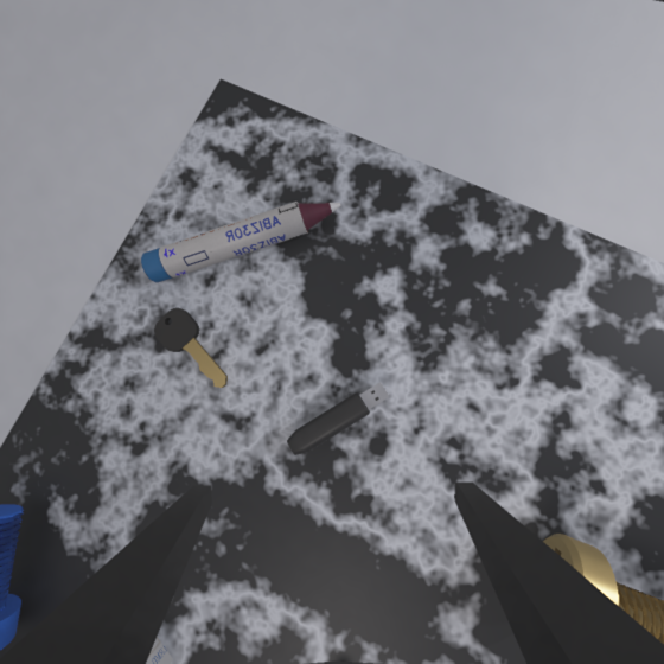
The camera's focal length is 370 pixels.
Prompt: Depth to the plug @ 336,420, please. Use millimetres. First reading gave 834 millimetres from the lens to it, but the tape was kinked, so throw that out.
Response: 172 millimetres.

